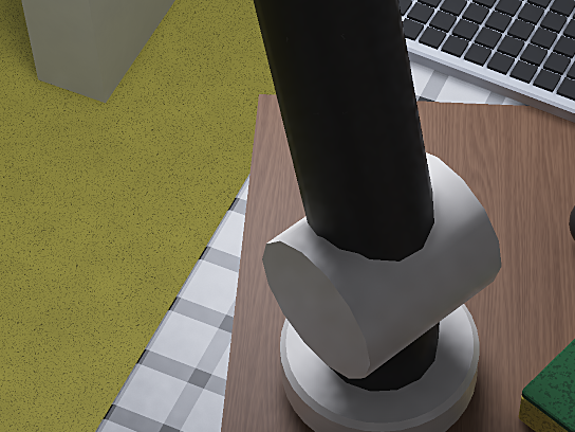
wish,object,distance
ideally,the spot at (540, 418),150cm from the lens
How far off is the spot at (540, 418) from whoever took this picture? 115.7cm.
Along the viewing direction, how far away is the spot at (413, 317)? 107cm.
